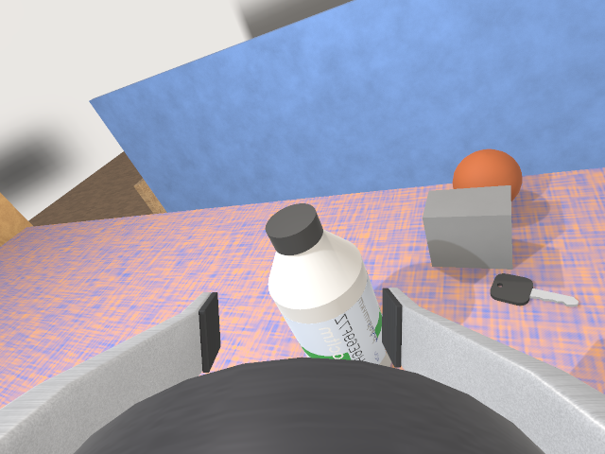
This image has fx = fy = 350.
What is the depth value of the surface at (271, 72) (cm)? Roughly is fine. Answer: 75
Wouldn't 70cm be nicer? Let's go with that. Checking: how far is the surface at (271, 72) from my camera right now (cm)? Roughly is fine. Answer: 75
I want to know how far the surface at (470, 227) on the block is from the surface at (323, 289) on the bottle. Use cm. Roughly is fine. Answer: 14
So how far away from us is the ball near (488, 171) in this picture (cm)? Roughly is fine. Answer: 30
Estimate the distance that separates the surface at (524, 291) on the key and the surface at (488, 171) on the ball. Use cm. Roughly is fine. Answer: 10
